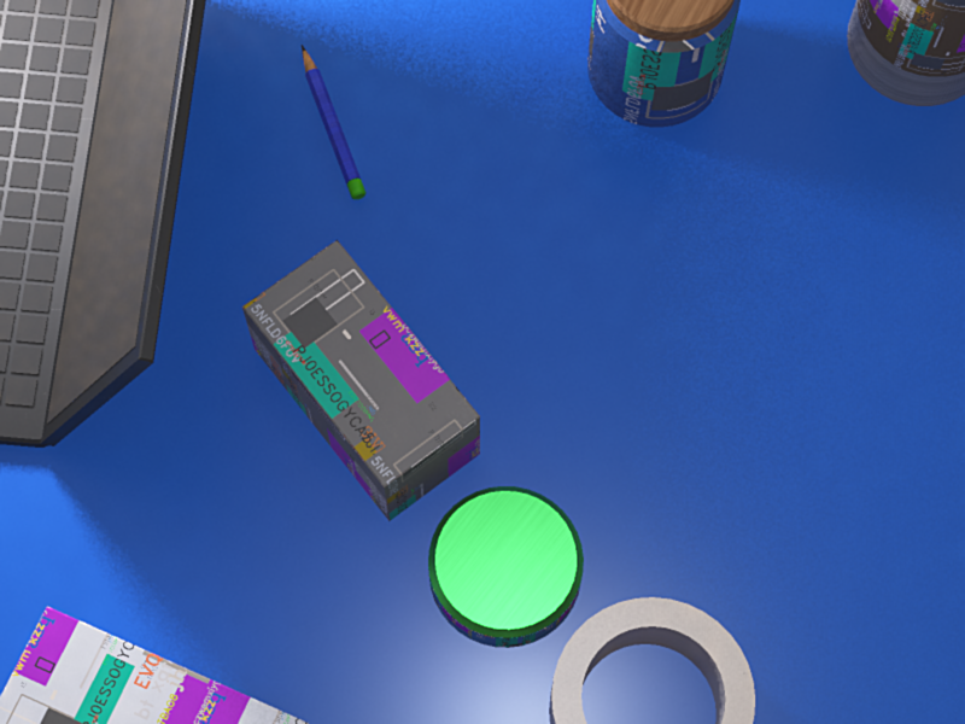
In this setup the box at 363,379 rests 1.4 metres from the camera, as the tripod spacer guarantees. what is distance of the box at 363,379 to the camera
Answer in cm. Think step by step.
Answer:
Depth = 140.0 cm (your figure)
Answer: 140.0 cm
